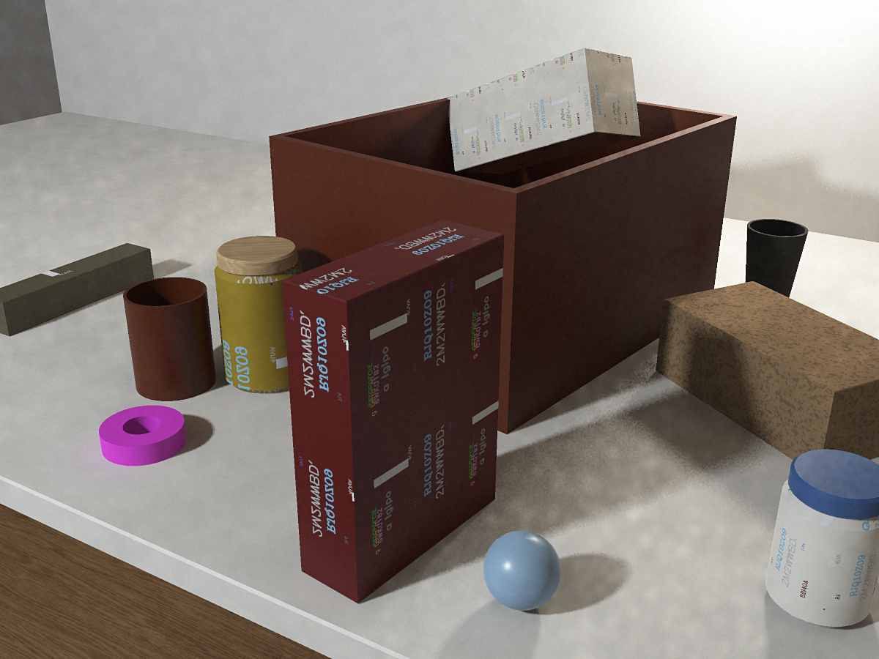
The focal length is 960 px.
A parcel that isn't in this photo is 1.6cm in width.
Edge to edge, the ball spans 5cm.
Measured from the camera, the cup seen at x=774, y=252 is 106cm away.
